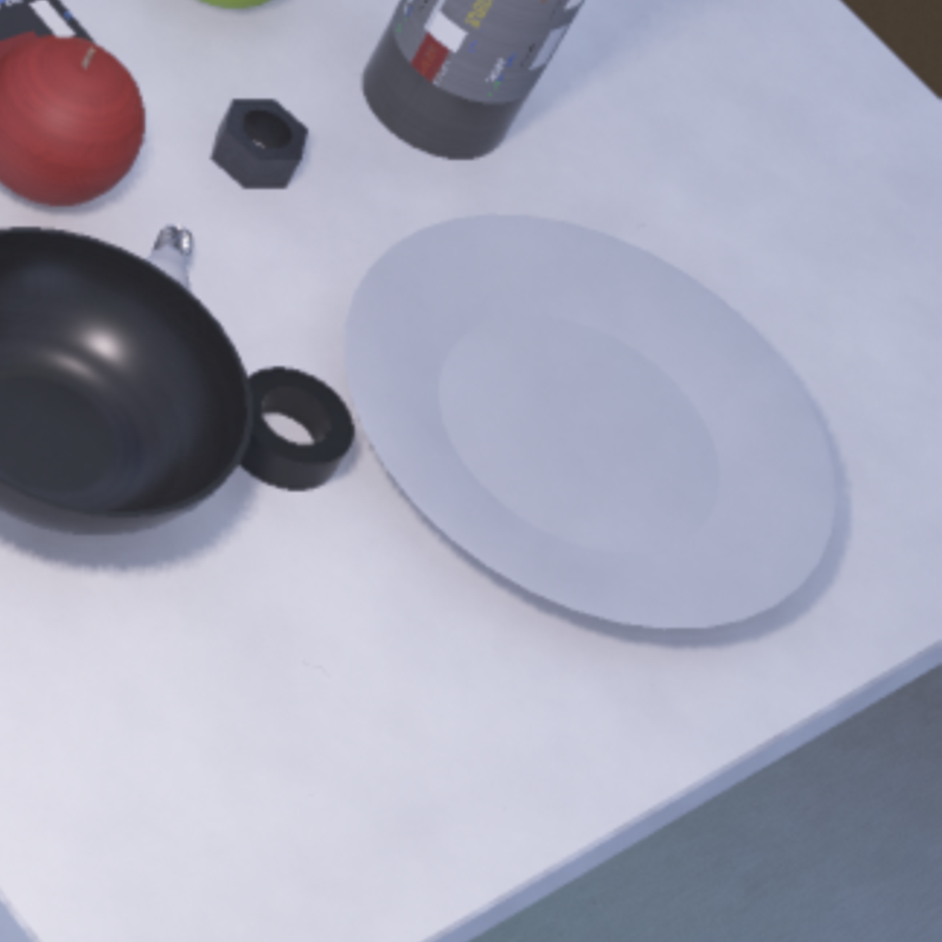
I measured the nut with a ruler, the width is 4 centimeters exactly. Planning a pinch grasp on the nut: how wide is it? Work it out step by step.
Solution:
Physical size = 4.0 cm, as given
Answer: 4.0 cm
